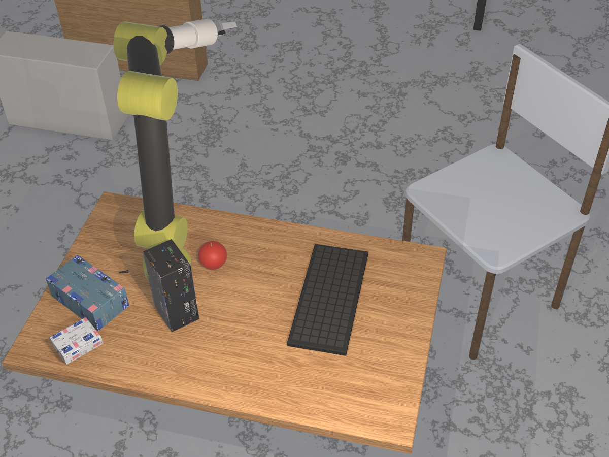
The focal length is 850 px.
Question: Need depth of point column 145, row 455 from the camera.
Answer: 2.57 metres

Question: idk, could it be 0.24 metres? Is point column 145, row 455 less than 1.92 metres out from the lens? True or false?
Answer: false

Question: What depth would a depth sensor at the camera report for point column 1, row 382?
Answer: 2.76 metres

